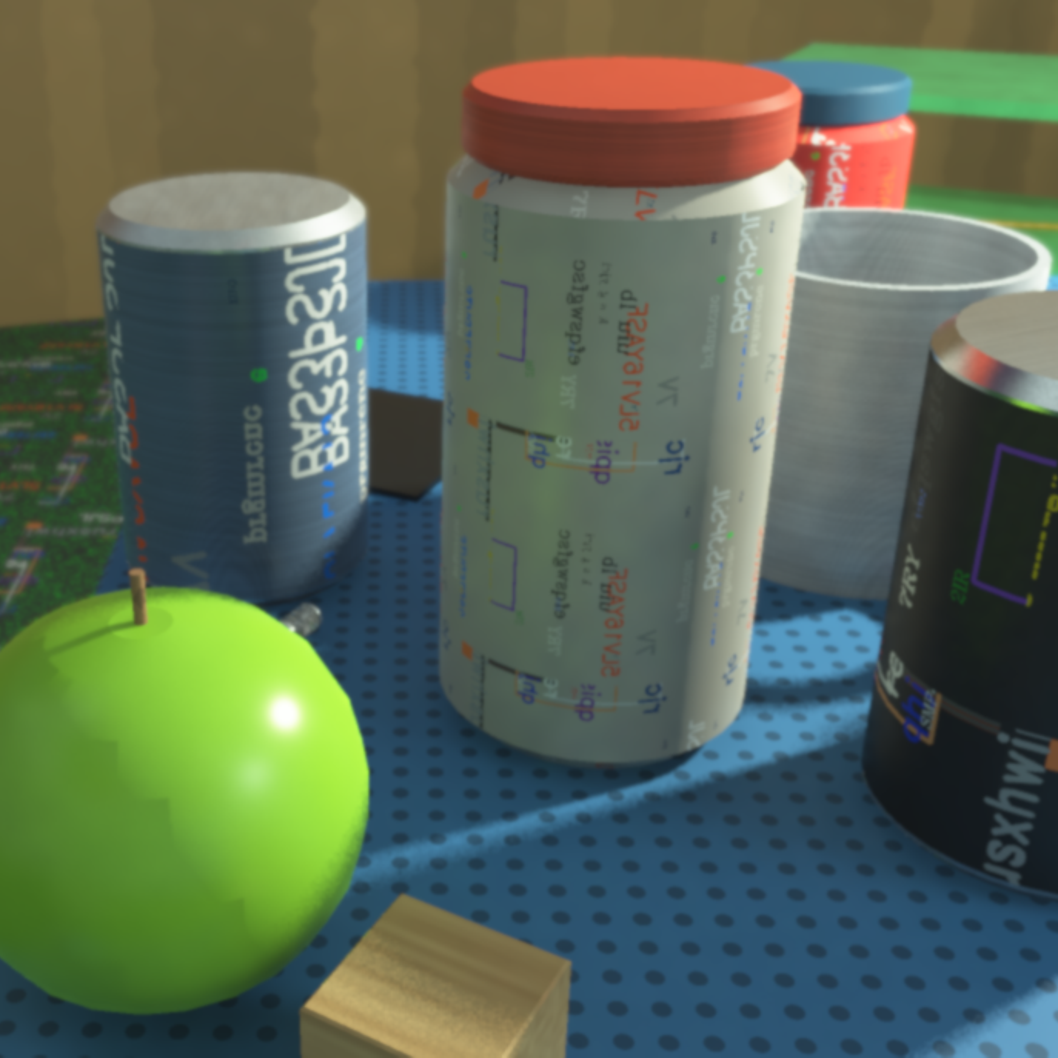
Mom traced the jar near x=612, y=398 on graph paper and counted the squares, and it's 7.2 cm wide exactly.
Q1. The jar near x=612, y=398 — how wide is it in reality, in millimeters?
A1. 72 mm

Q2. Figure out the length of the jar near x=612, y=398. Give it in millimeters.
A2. 160 mm

